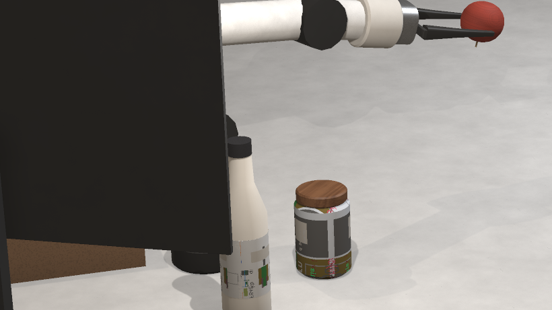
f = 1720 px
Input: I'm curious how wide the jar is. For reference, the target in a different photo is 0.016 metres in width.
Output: 0.07 metres
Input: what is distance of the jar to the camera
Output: 2.17 metres
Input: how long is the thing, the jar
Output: 0.13 metres
